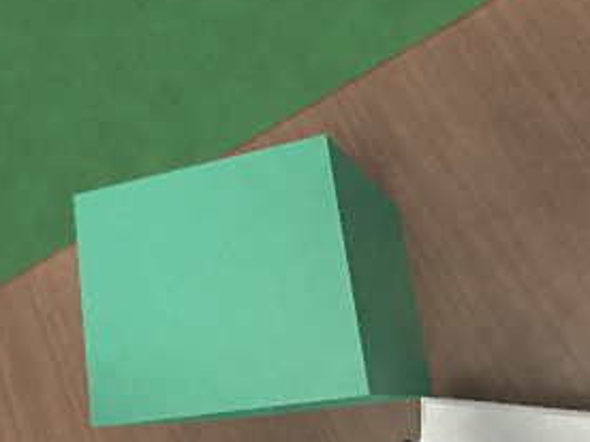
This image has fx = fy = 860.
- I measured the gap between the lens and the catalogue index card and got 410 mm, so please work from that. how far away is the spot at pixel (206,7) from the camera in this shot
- I'd estimate 1283 mm.
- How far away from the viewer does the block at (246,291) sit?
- 142 mm.
